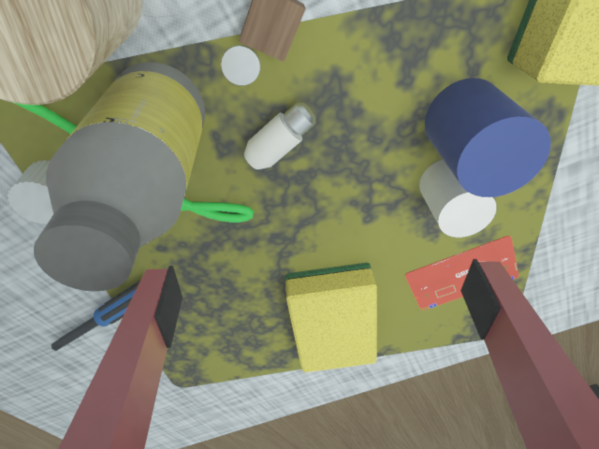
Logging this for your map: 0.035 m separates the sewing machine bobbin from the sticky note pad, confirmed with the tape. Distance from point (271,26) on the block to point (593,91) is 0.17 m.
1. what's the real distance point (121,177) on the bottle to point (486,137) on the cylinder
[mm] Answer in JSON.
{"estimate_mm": 143}
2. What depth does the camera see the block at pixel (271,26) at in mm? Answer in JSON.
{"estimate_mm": 170}
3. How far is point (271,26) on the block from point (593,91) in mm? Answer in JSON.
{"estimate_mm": 170}
